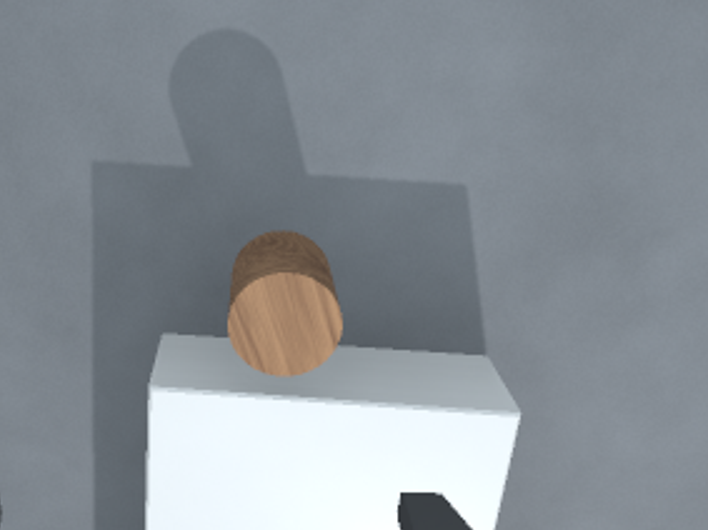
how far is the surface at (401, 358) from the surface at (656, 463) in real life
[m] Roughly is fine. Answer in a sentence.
My estimate is 0.09 m.
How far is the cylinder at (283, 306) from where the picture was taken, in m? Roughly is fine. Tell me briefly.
Close to 0.19 m.
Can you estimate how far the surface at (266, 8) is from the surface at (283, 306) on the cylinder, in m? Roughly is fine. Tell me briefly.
0.07 m or so.
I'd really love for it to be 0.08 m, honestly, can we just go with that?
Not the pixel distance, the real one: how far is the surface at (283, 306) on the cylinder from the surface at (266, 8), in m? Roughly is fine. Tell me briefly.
About 0.07 m.
